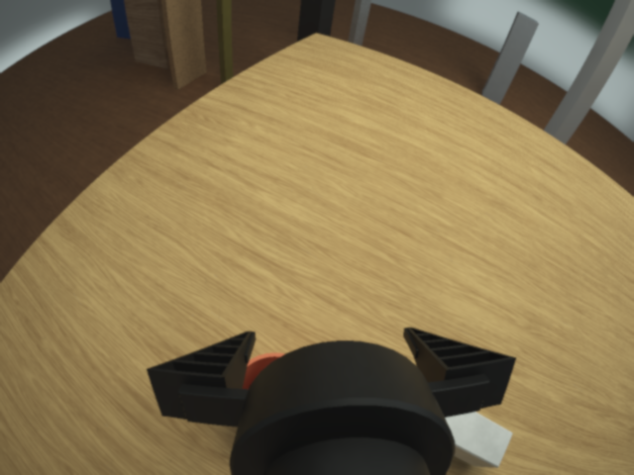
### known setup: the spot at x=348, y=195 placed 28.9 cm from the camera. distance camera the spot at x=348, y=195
28.9 cm

